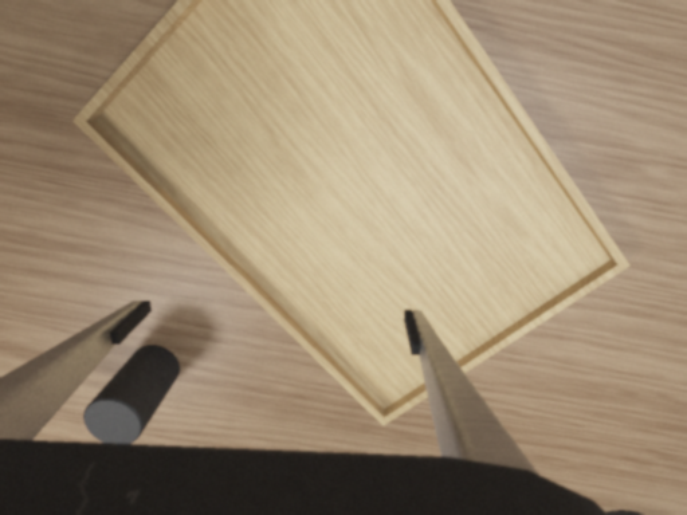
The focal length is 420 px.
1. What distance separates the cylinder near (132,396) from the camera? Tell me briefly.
The depth is 28.8 centimeters.
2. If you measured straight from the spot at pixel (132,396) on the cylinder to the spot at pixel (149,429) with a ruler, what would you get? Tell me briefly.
About 10.7 centimeters, straight-line.
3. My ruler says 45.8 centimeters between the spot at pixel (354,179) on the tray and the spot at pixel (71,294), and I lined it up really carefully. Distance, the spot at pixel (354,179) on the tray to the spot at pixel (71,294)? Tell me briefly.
The answer is 45.8 centimeters.
